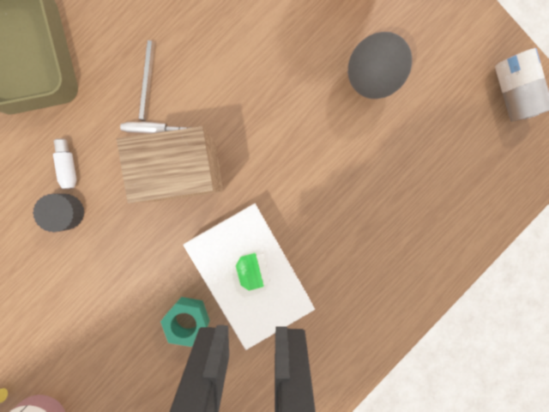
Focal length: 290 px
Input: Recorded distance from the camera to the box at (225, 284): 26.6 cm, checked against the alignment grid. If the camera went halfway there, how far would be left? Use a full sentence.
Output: It works out to 13.3 cm.
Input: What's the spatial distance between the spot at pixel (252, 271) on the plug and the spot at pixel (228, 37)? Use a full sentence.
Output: A string stretched from the spot at pixel (252, 271) on the plug to the spot at pixel (228, 37) would measure 23.1 cm.
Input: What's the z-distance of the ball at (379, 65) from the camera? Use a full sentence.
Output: The distance between the lens and the ball at (379, 65) is 24.7 cm.
